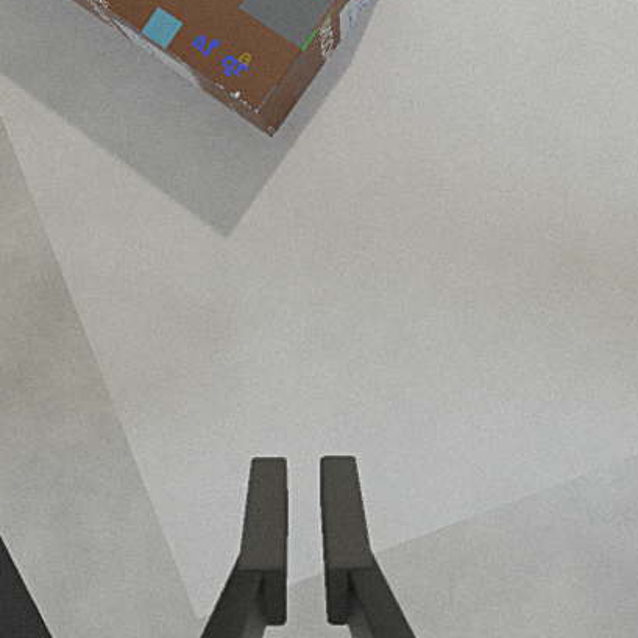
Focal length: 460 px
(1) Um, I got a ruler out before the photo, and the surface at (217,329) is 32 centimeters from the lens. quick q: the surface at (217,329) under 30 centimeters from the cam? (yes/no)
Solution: No.
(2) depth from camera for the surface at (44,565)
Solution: Around 34 centimeters.
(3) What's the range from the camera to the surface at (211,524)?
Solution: Around 33 centimeters.
